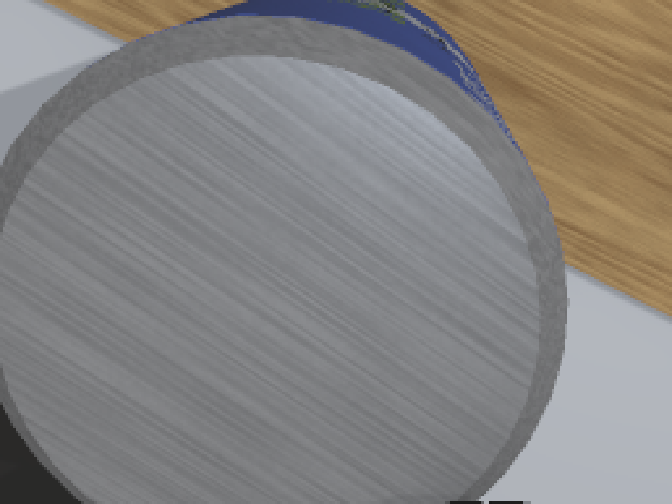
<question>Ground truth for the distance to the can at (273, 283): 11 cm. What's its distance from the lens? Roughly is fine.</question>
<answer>It's 11 cm.</answer>
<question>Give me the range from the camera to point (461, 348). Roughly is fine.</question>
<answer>That's 11 cm.</answer>
